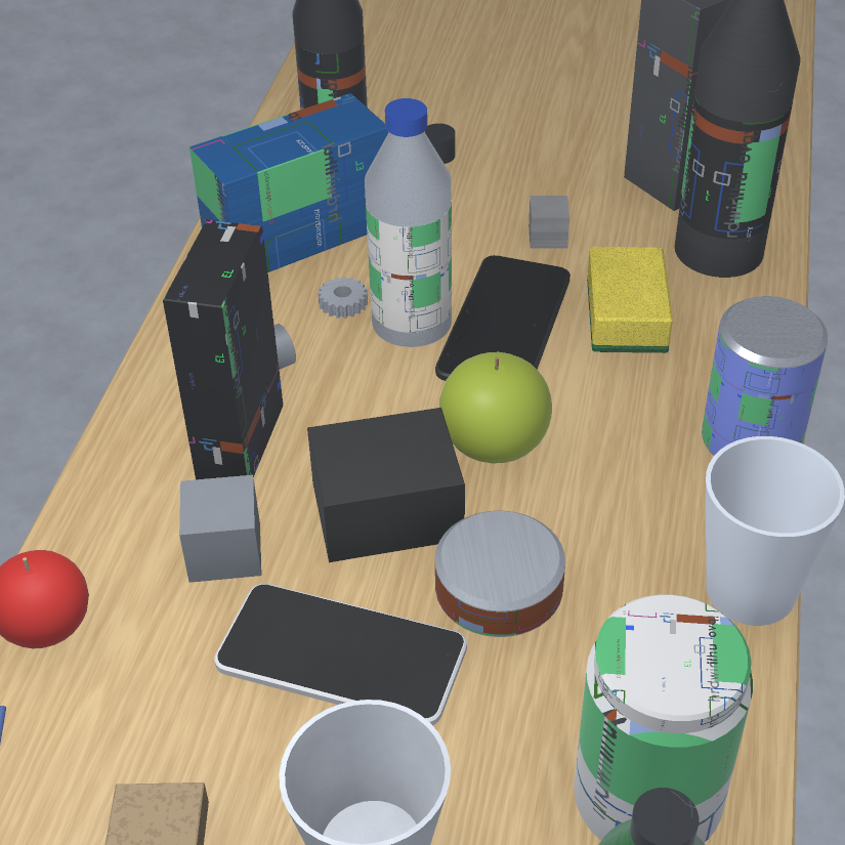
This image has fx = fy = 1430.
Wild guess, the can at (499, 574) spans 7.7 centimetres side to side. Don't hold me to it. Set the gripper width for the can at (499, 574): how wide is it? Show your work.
Distance from the camera ≈ 91.6 cm
Endpoints: (435, 573), (563, 573)
Size in pixels = 563 − 435 = 128 px
Real size = distance from the camera × size in pixels / focal length = 91.6 × 128 / 1430 = 8.2 cm
